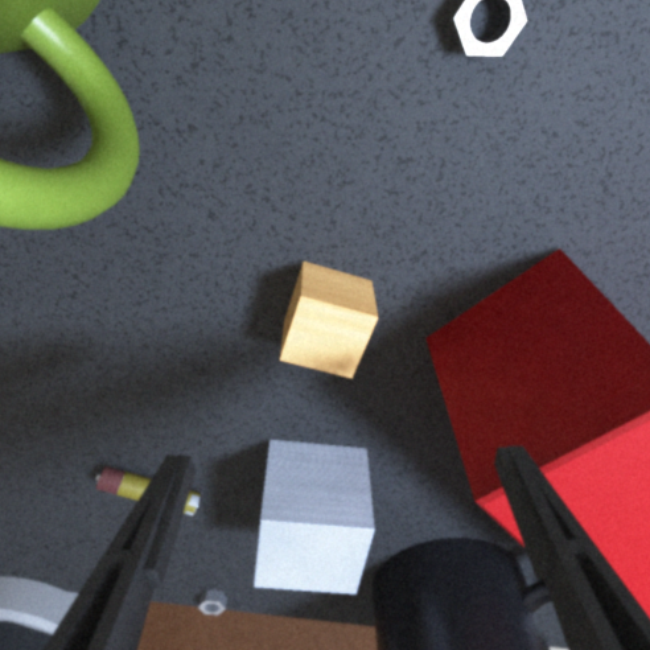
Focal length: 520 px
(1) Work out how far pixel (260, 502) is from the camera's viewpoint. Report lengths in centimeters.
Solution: 24.6 cm.
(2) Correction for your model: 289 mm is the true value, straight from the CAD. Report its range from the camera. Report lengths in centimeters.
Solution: 28.9 cm.
